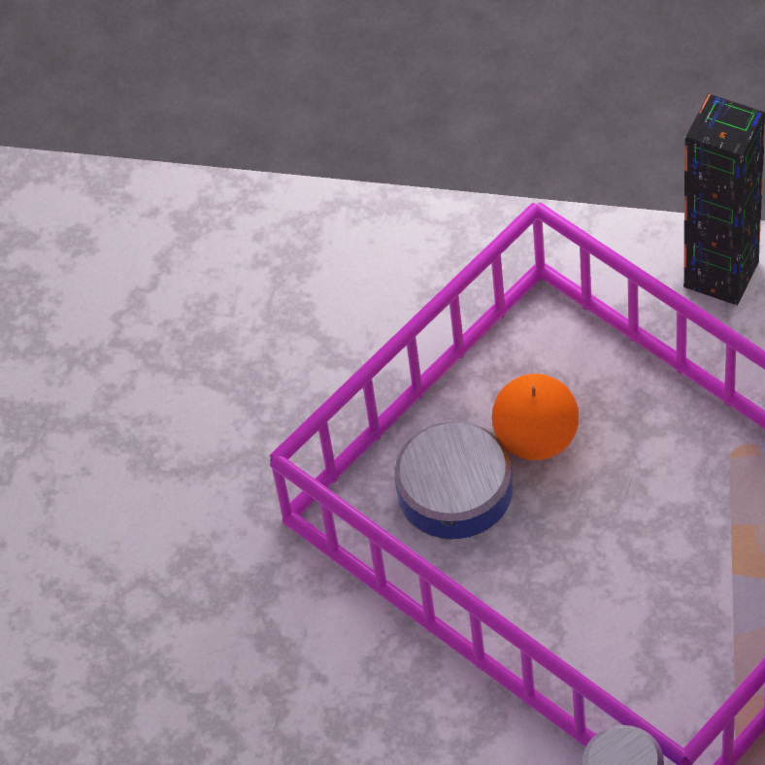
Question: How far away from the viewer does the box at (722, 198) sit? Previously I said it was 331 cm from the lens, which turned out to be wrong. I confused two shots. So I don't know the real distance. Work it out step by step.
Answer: Real size ~ 6.0 cm
Opposite edges: (685, 197), (761, 201)
Size in pixels = sqrt((761 - 685)**2 + (201 - 197)**2) = 76 px
Focal length ~ 2950 px
Depth = focal length * real size / size in pixels = 2950 * 6.0 / 76 = 232.9 cm
